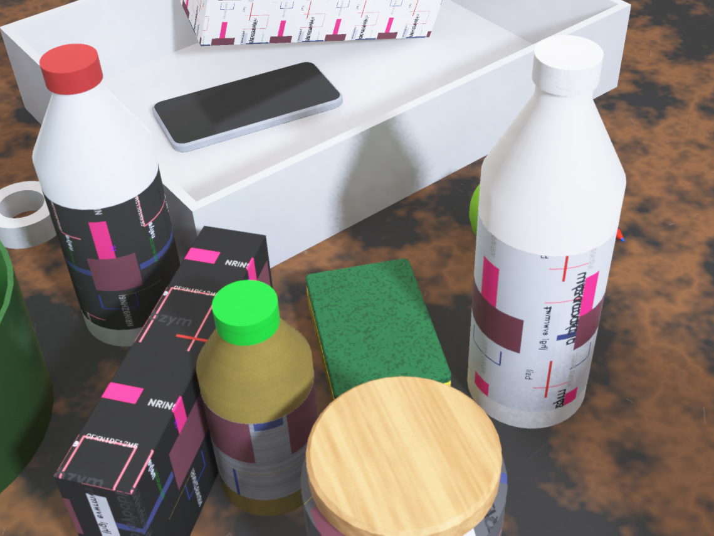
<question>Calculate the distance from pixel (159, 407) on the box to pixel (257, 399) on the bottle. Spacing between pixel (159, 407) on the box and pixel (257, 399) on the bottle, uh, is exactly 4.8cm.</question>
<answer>I get 4.8cm.</answer>
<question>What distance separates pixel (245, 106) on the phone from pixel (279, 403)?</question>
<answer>It comes to 38.6cm.</answer>
